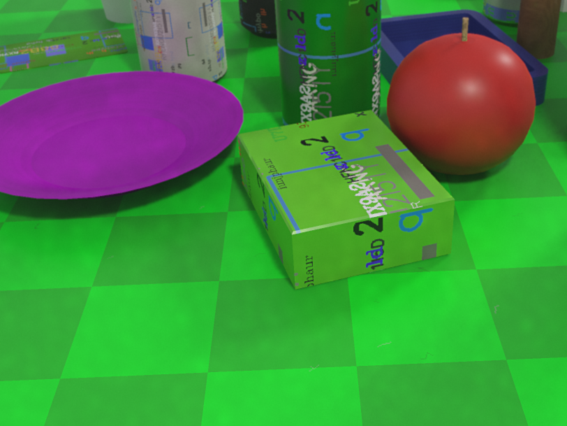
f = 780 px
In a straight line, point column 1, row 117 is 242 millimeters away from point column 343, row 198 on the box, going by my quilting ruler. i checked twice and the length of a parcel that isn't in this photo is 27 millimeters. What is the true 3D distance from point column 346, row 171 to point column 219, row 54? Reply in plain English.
Straight line: 202 millimeters.
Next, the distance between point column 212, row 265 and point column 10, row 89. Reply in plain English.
It comes to 276 millimeters.
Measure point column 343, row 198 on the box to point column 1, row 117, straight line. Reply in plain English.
You said it's 242 millimeters.
